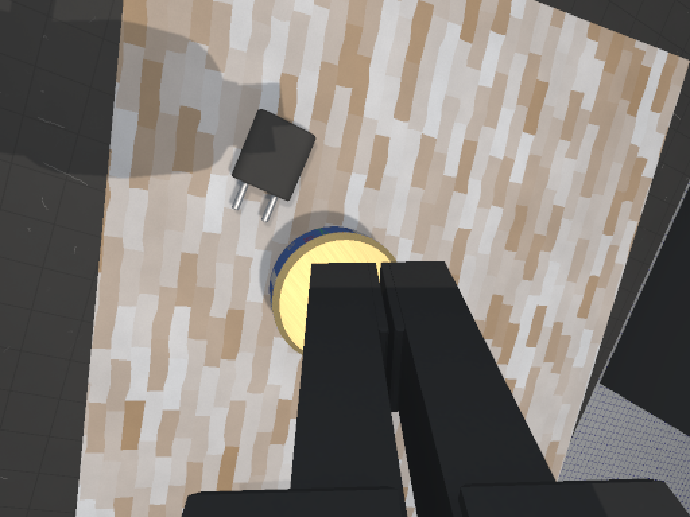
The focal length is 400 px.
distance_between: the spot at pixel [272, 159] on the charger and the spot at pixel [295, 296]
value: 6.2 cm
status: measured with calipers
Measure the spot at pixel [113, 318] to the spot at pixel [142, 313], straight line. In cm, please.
About 1.2cm.
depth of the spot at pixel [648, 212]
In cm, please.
About 25.5cm.
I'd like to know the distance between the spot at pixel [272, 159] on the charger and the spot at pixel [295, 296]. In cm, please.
6.2cm.
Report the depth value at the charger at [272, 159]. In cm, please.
About 17.8cm.
